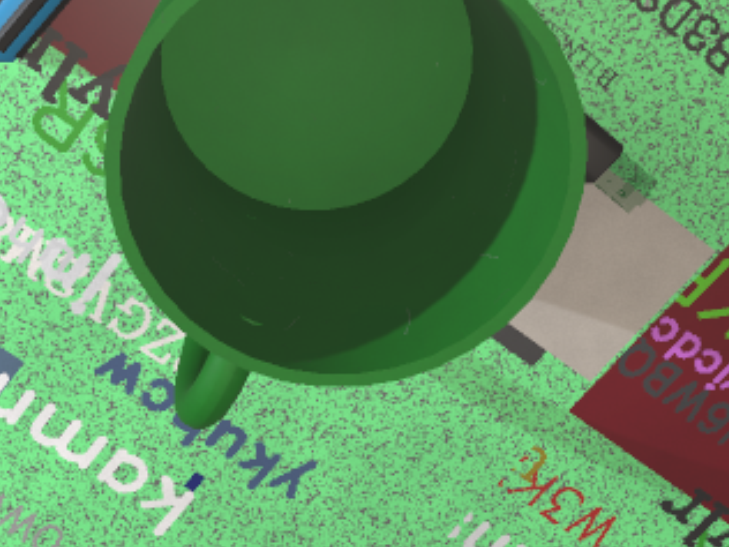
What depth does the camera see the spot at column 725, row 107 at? 12.5 inches
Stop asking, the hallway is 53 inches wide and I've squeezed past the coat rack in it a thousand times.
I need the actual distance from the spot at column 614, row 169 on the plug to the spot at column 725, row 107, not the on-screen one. 1.5 inches
